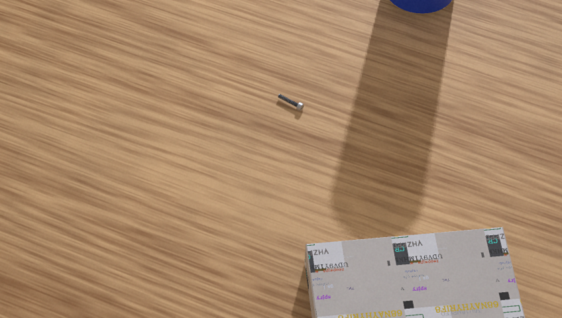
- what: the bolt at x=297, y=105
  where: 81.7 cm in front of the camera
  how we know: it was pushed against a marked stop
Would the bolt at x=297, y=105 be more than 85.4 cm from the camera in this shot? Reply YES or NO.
NO
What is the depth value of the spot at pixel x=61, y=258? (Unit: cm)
approx. 75.5 cm
